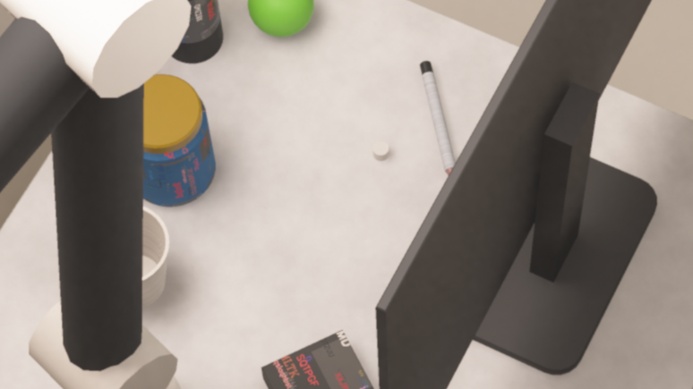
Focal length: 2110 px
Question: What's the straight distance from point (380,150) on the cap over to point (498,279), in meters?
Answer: 0.25 meters

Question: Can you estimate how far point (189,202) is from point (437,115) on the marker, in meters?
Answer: 0.25 meters

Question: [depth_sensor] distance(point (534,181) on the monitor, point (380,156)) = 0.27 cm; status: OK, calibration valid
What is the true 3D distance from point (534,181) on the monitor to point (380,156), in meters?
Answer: I think there's been a mix-up: it looks like 0.27 meters, not 0.27 cm.

